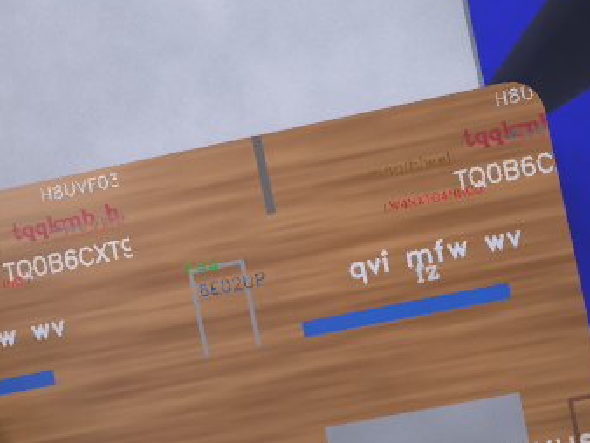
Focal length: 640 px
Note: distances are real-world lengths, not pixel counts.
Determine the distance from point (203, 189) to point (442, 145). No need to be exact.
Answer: Approximately 3 inches.
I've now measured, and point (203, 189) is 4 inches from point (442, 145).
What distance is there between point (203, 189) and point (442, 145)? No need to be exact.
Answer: 4 inches.
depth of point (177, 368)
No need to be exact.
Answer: Approximately 11 inches.
